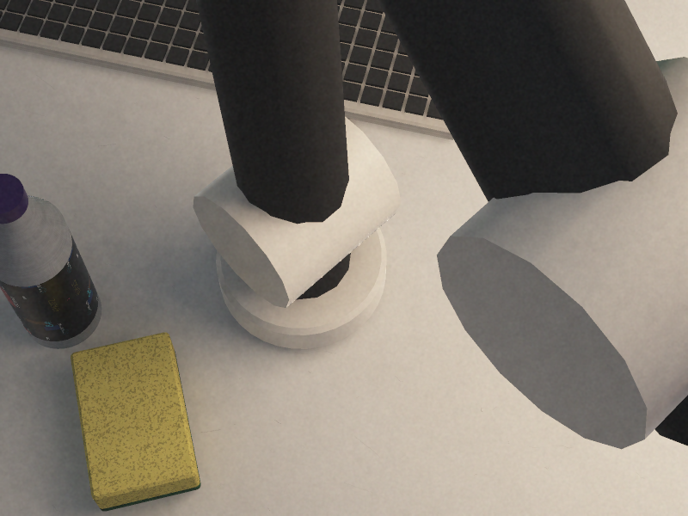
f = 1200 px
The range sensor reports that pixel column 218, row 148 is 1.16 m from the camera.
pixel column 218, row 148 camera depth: 1.16 m.
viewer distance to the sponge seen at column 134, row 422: 0.99 m.
